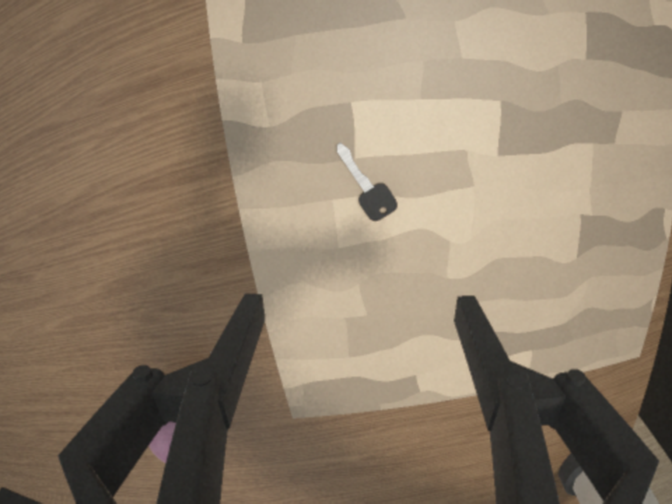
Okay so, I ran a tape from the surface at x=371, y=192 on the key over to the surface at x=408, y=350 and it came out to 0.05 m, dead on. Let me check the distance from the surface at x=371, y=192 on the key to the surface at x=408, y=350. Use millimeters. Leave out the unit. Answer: 50
